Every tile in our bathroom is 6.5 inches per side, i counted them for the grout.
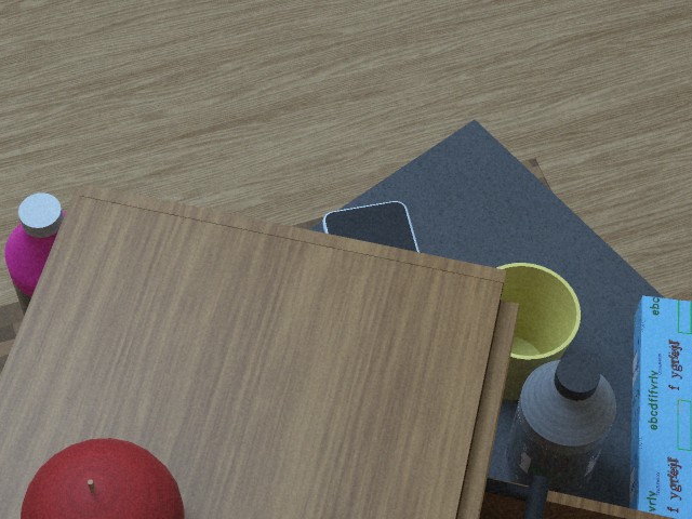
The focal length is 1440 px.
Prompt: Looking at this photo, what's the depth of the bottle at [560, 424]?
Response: It's about 39.4 inches away.

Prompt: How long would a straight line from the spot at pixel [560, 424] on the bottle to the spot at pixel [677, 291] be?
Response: Roughly 45 inches.

